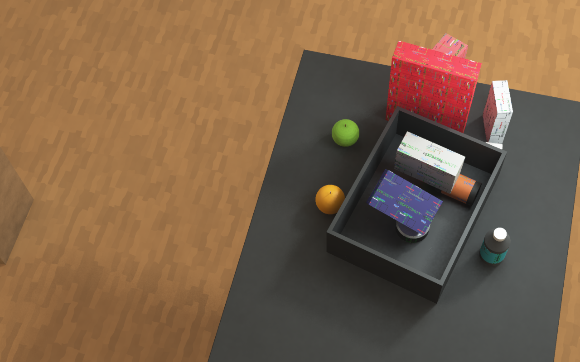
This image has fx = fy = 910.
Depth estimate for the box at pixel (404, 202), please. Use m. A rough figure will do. It's about 2.2 meters away.
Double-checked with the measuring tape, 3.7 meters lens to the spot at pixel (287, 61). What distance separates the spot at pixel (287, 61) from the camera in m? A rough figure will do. 3.7 meters from the camera.
